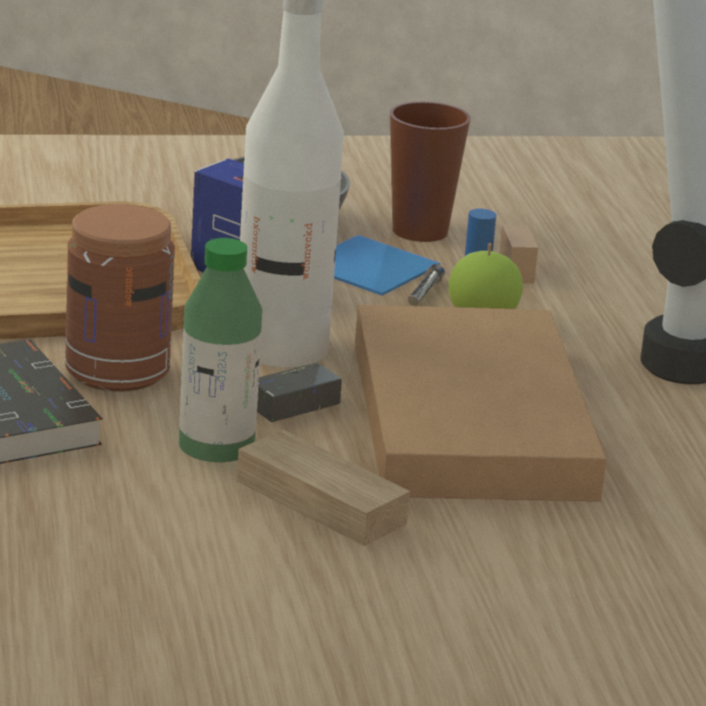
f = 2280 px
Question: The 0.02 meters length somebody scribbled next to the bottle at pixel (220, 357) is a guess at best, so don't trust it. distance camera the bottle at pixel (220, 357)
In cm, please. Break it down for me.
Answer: Real span ≈ 16.5 cm
Endpoints: (215, 462), (227, 238)
Span in the image = √((227 - 215)² + (462 - 238)²) = 224 px
Depth = focal length × real span / span in the image = 2280 × 16.5 / 224 = 167.9 cm
